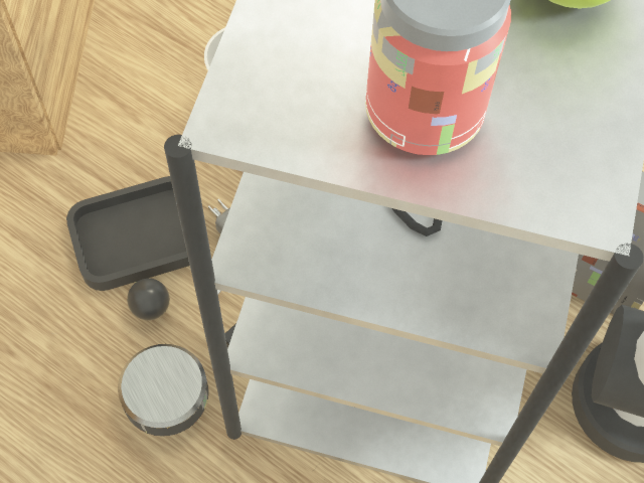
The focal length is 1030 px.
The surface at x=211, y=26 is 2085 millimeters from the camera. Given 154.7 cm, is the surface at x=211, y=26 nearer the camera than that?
no

